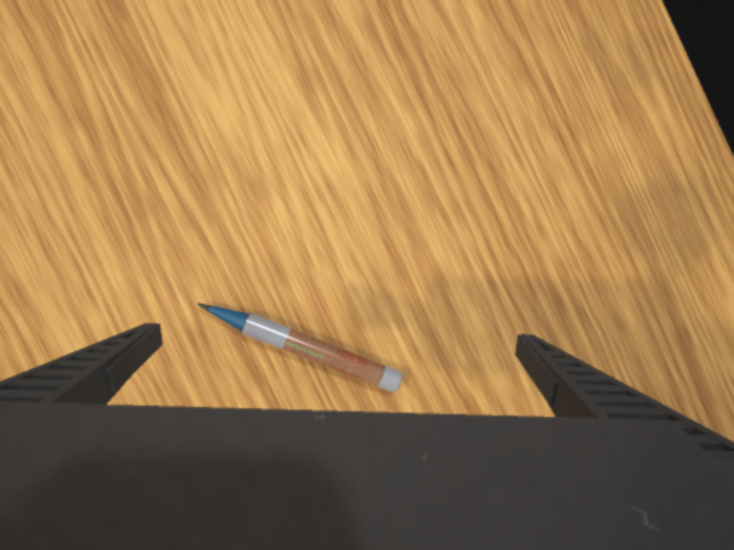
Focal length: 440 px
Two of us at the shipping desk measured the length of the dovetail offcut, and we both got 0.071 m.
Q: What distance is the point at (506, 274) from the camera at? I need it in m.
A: Around 0.26 m.
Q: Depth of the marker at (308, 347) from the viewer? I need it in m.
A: Approximately 0.228 m.
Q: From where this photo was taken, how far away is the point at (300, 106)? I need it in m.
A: 0.246 m or so.
